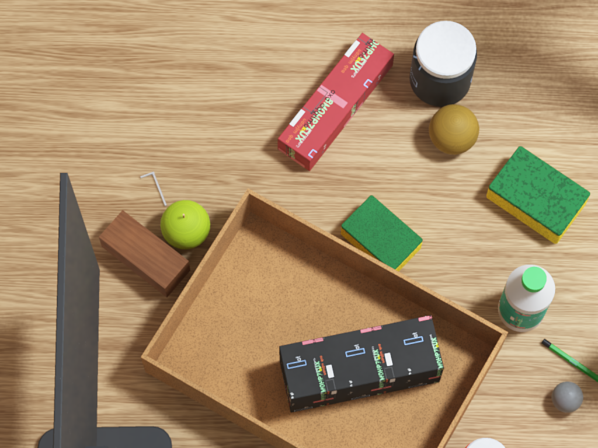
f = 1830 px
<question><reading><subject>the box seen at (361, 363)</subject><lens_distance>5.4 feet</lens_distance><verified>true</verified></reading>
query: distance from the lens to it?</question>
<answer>5.4 feet.</answer>
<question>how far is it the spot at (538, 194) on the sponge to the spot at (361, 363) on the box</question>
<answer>0.8 feet.</answer>
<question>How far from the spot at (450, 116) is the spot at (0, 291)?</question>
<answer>1.5 feet.</answer>
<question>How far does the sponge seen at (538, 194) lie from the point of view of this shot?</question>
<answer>5.7 feet.</answer>
